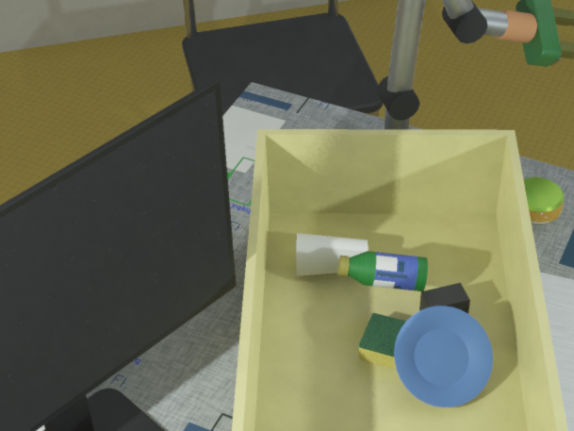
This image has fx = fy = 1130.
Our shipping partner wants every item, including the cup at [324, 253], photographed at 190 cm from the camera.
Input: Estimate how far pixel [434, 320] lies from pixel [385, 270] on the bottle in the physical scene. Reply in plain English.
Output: Looks like 11 cm.
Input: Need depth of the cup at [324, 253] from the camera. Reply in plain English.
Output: Roughly 173 cm.
